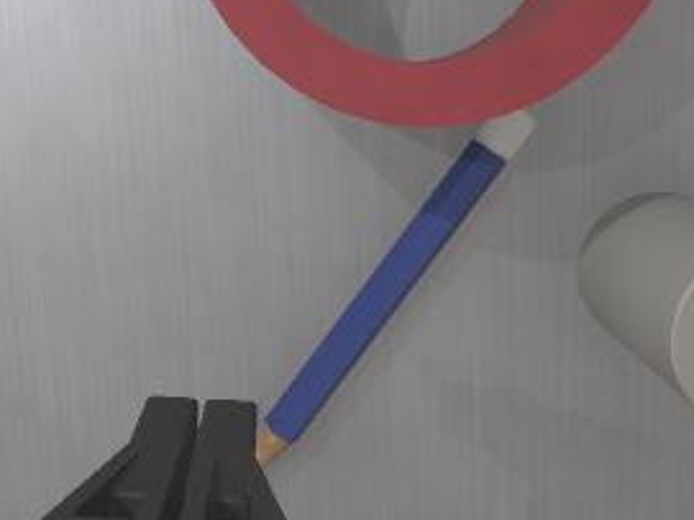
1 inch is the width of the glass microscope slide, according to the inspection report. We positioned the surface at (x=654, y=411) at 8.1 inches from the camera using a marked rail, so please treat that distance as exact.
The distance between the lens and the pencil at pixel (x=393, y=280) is 7.4 inches.
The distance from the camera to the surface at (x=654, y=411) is 8.1 inches.
